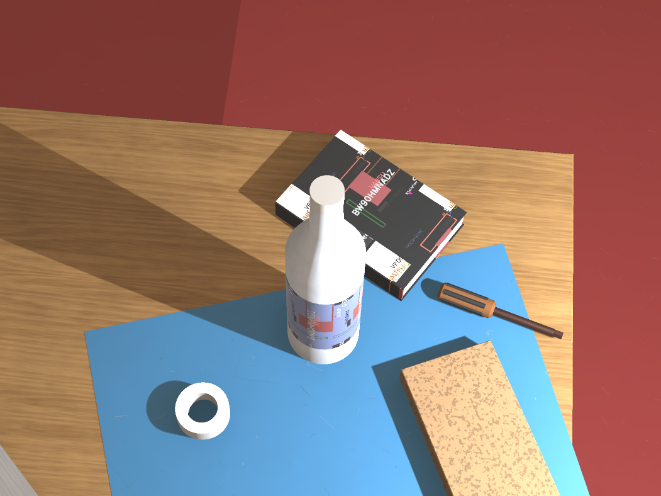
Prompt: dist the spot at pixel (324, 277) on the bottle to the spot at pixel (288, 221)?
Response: 254 mm

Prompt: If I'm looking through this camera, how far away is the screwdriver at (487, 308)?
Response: 1361 mm.

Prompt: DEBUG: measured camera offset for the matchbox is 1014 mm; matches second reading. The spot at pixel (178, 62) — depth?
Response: The depth is 2532 mm.

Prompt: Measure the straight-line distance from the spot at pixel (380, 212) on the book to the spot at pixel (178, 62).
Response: Roughly 1230 mm.

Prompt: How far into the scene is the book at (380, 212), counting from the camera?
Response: Approximately 1401 mm.

